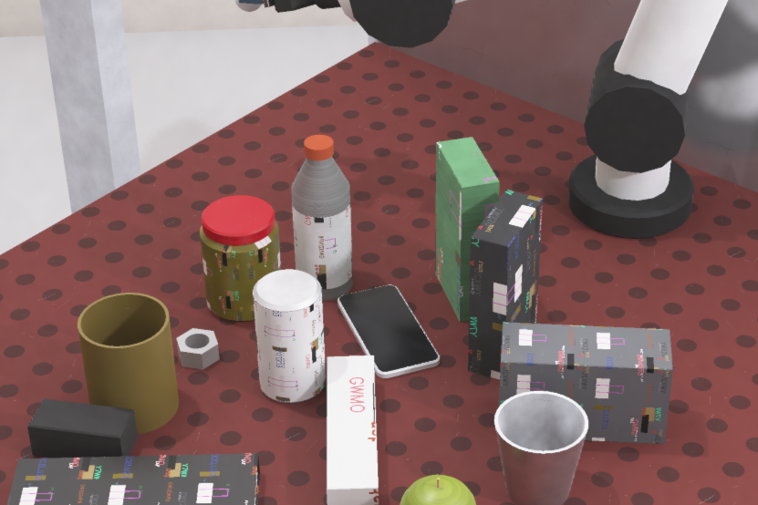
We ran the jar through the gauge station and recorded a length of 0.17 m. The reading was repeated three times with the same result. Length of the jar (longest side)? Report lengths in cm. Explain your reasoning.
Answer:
Physical size: about 17.0 cm, as given
Answer: 17.0 cm
